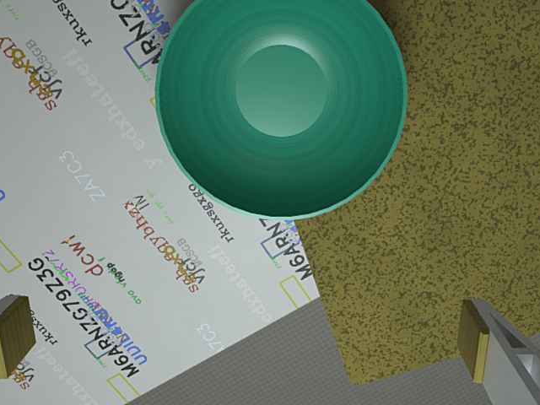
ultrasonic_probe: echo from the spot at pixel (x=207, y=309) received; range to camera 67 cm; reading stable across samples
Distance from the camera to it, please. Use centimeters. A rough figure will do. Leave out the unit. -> 67
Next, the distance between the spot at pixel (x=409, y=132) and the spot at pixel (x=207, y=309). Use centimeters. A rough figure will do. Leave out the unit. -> 32
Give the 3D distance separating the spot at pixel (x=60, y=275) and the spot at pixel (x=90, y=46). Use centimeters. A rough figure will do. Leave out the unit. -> 27
